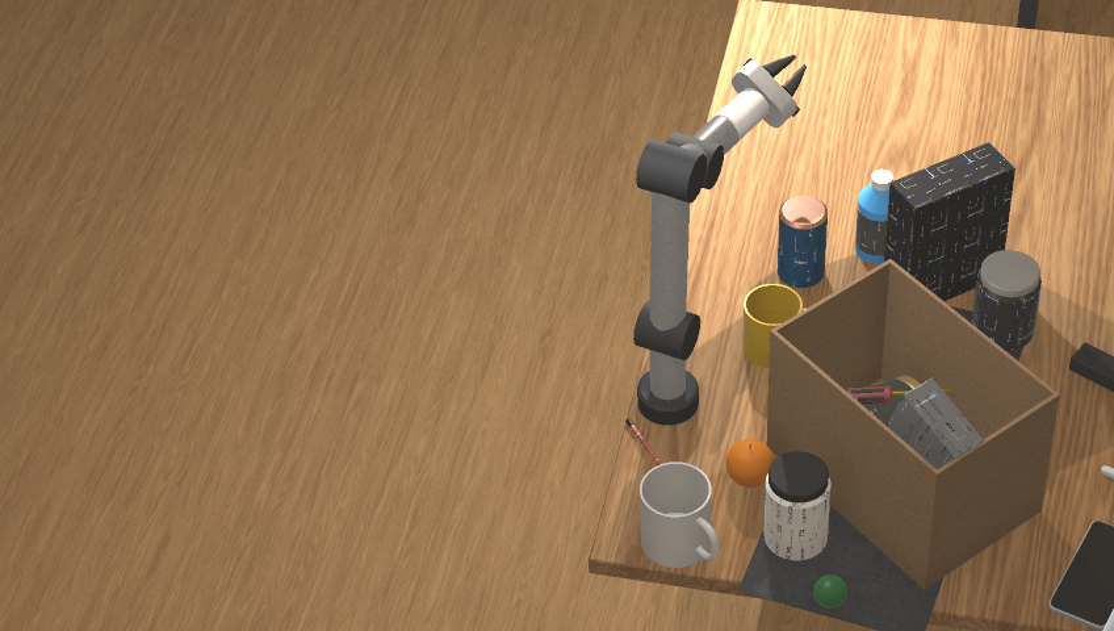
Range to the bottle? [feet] 10.8
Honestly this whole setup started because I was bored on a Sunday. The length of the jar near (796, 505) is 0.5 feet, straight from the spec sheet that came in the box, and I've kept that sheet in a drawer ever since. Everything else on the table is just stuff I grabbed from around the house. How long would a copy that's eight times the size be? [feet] 4
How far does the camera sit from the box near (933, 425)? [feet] 10.1
